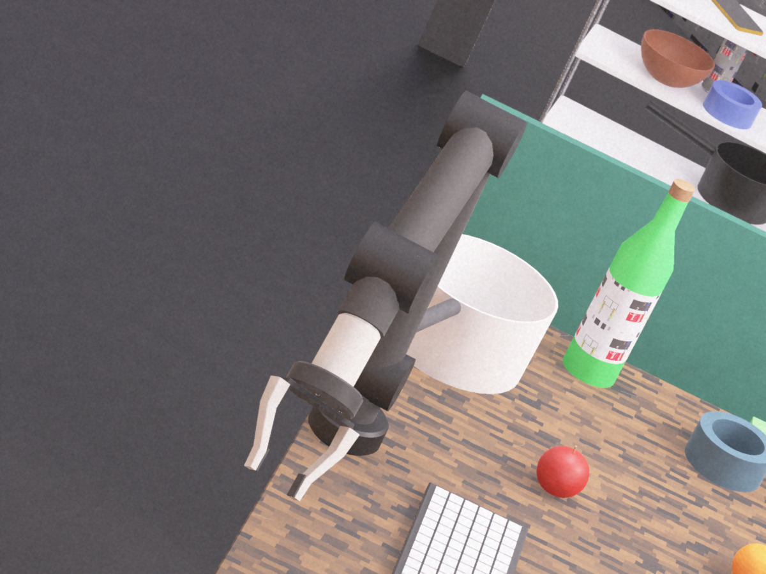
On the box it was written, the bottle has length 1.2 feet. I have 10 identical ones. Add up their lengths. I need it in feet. 12 feet
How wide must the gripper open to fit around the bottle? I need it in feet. 0.3 feet
